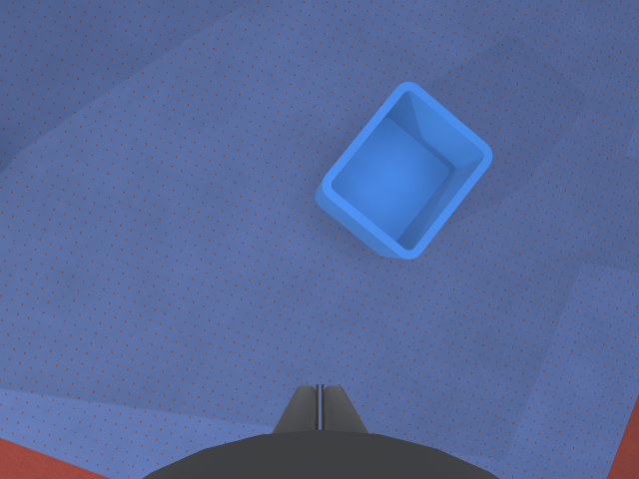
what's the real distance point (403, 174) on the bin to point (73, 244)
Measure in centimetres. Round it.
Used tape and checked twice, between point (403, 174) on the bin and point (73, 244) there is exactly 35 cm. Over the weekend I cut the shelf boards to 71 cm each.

35 cm

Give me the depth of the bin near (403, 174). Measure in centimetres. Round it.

45 cm

